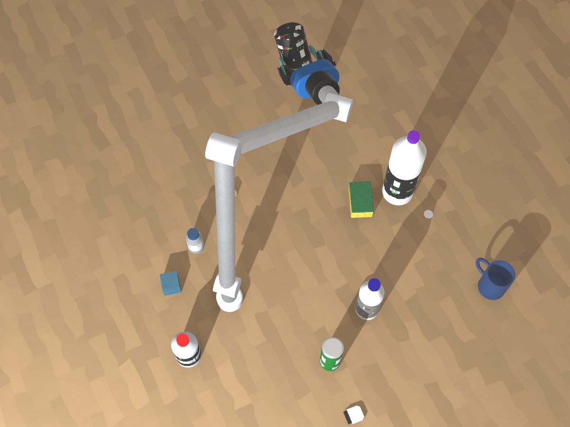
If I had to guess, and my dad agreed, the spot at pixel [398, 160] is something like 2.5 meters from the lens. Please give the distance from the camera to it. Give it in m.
About 2.08 m.
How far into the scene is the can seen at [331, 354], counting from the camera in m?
About 1.97 m.
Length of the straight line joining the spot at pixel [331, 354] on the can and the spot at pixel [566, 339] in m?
About 0.64 m.
